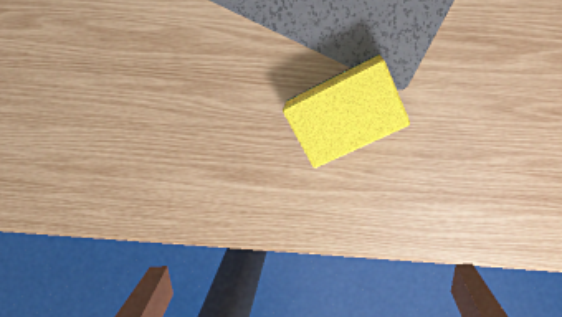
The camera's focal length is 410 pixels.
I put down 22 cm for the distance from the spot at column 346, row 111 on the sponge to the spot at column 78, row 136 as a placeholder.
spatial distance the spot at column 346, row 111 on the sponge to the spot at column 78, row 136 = 30.7 cm
